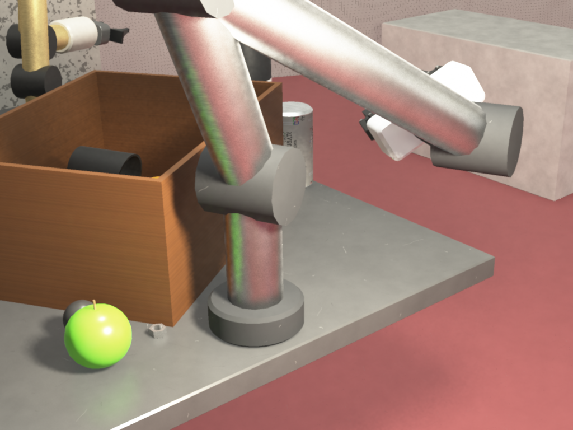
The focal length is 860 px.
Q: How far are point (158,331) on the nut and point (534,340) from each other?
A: Somewhere around 1.429 m.
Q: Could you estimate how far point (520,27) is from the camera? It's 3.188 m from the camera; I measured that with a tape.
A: The depth is 3.188 m.
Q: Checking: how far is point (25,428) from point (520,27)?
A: It comes to 2.799 m.
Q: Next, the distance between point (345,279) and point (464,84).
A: It comes to 0.297 m.
